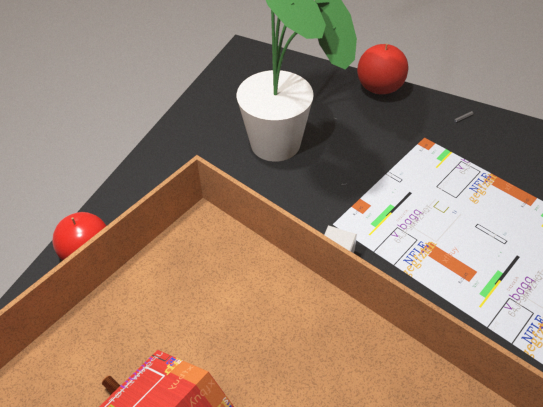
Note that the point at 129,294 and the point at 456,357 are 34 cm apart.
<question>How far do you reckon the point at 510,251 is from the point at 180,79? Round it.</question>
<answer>148 cm</answer>
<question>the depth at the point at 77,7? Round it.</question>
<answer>224 cm</answer>
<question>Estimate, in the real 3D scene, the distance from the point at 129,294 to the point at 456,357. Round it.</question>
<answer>34 cm</answer>
